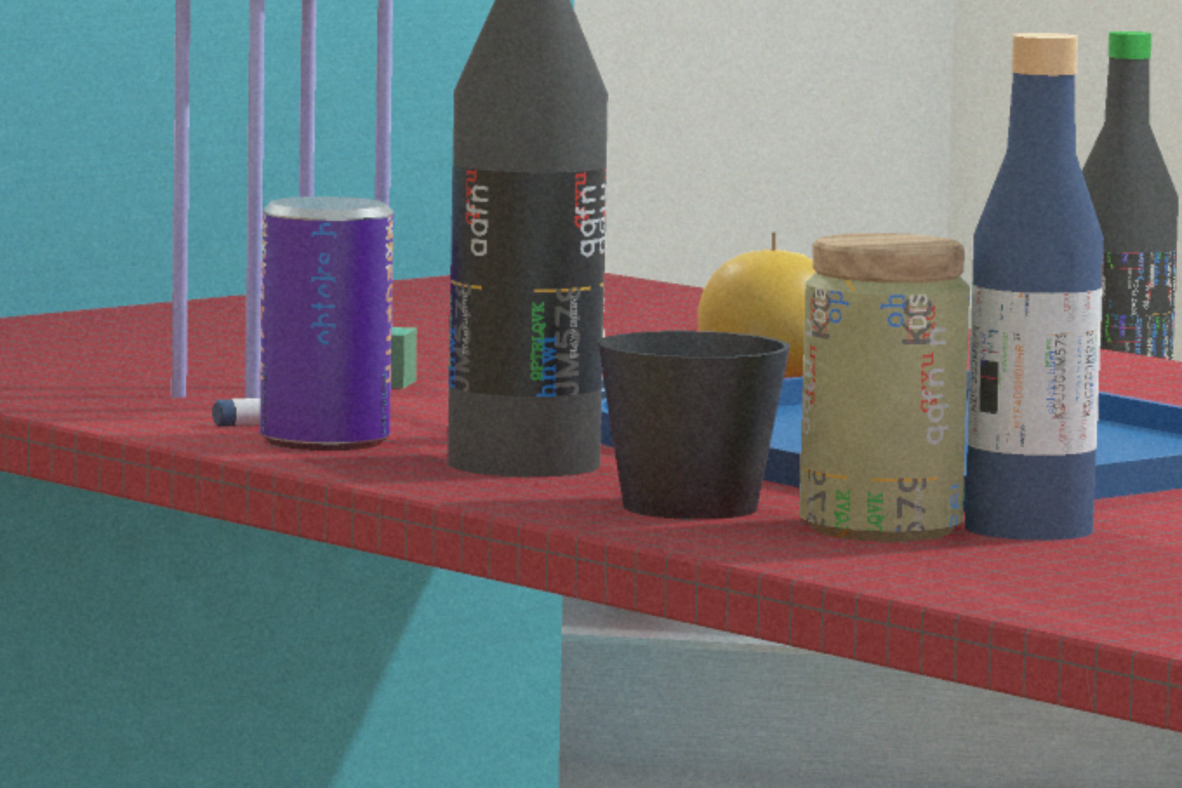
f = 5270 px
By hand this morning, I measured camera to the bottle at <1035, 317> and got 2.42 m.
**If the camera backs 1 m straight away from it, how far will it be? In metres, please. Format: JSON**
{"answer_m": 3.42}

